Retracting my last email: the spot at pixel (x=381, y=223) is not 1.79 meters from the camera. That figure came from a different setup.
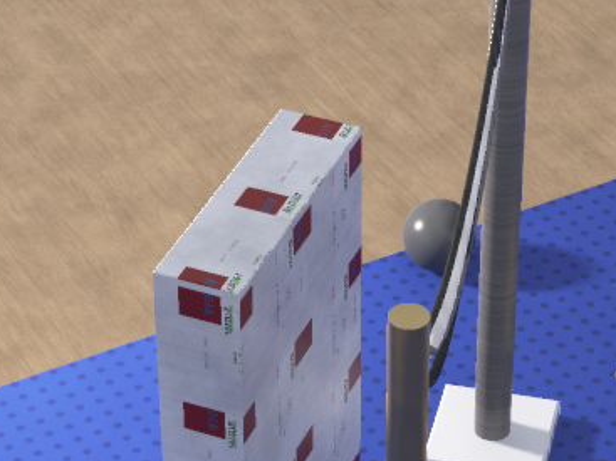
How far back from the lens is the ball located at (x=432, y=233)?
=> 1.95 meters
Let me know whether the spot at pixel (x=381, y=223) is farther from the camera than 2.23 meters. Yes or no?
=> Yes
